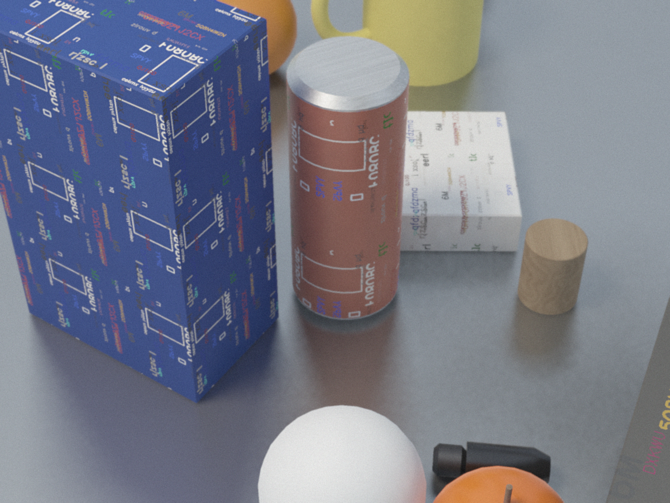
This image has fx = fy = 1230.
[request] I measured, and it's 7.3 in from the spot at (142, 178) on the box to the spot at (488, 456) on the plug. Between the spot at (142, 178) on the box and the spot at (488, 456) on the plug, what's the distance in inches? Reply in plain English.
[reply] Based on your figure, 7.3 in.
